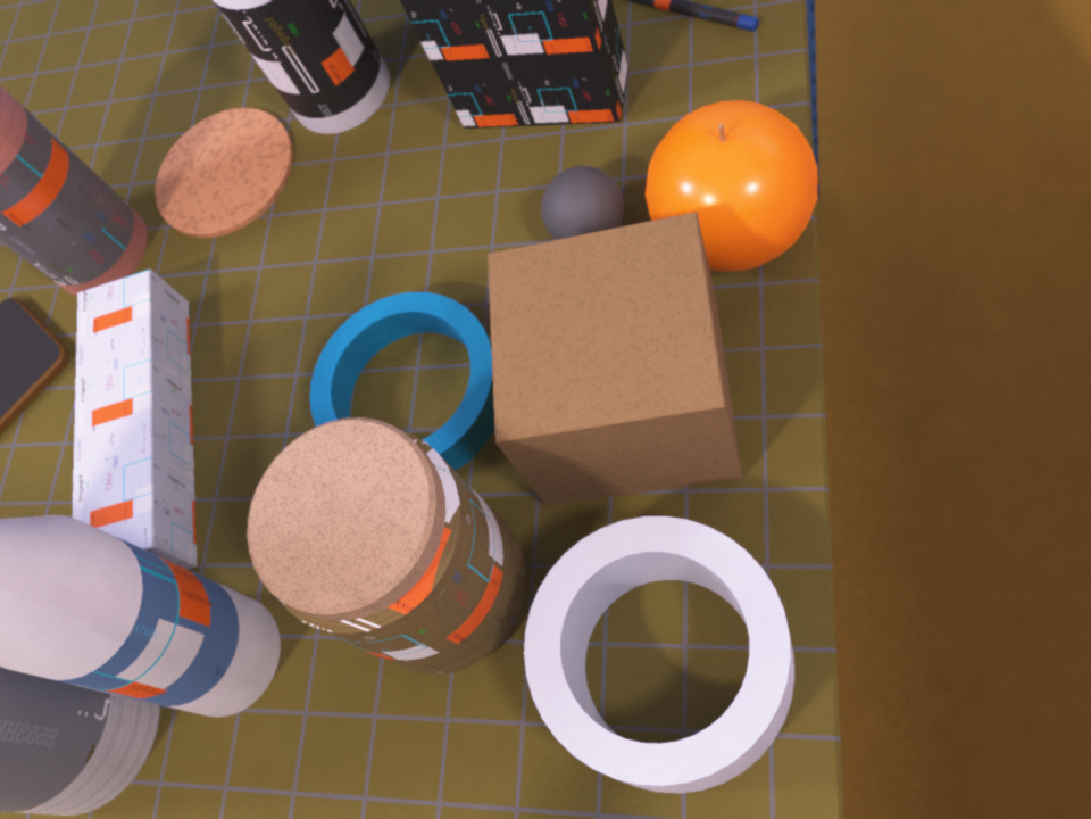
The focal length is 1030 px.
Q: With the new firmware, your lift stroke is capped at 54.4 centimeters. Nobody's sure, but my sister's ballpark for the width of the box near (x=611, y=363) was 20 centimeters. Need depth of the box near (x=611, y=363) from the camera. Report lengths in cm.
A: 42.1 centimeters
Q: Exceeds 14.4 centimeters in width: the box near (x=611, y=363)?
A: No
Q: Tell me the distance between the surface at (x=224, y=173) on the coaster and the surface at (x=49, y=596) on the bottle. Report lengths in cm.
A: 34.7 centimeters
